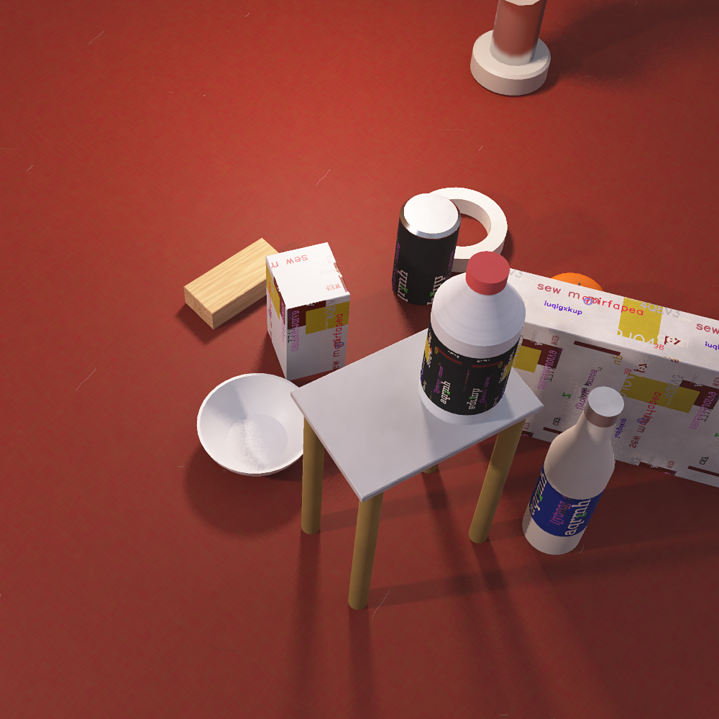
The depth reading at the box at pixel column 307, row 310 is 1.104 m.
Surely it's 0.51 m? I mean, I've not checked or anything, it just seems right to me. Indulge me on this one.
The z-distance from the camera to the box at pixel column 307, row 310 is 1.104 m.
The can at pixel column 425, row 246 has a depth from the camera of 1.178 m.
